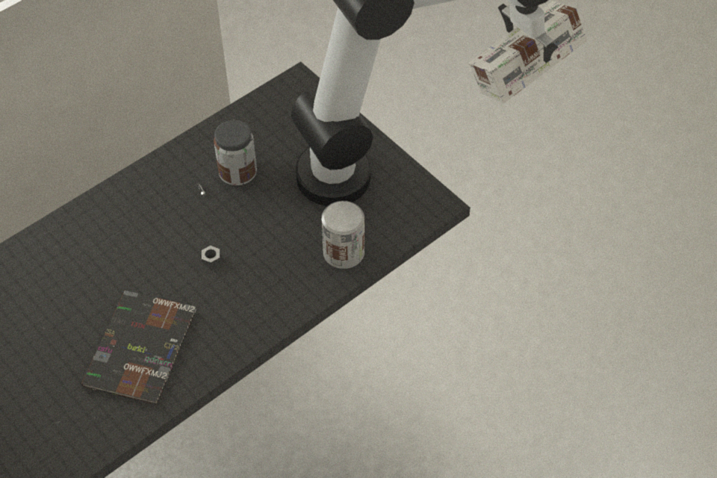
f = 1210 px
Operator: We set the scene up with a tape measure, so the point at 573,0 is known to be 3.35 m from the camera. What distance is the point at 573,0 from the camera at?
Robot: 3.35 m
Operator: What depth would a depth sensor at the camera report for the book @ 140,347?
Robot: 1.91 m
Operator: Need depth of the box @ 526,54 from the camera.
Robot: 2.08 m
